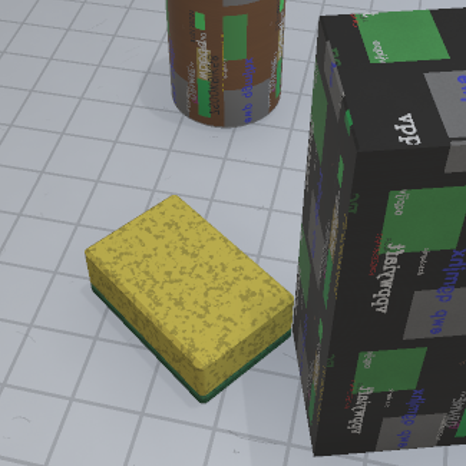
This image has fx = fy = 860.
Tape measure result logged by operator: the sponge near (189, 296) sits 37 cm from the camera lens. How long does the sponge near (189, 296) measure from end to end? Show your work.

Distance from the camera: about 37.0 cm (from the question)
Edge pixels: (126, 224), (257, 361)
Size in the image = sqrt((257 - 126)^2 + (361 - 224)^2) = 190 px
Physical size = distance from the camera * size in the image / focal length = 37.0 * 190 / 860 = 8.2 cm
